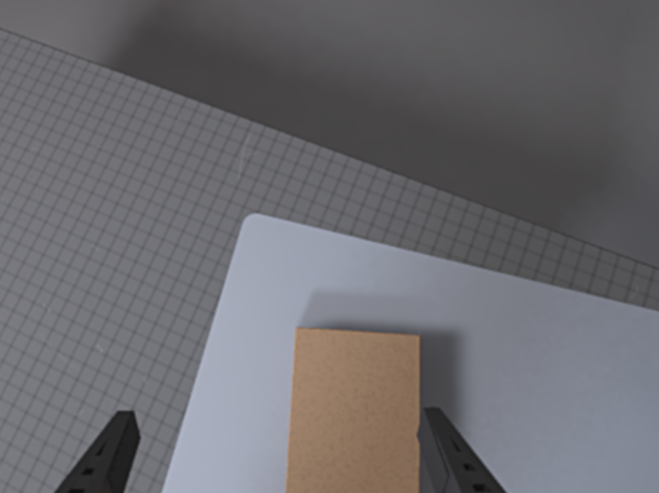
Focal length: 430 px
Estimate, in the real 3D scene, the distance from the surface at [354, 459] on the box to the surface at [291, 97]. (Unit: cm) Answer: 91.9 centimeters
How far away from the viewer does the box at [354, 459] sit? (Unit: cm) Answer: 27.2 centimeters
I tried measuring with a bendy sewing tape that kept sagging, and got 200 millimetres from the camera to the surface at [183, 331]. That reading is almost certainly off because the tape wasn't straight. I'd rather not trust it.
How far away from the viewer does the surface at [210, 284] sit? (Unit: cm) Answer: 31.6 centimeters
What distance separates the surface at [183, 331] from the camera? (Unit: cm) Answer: 30.8 centimeters
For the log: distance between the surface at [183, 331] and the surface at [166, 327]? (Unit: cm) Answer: 1.4 centimeters
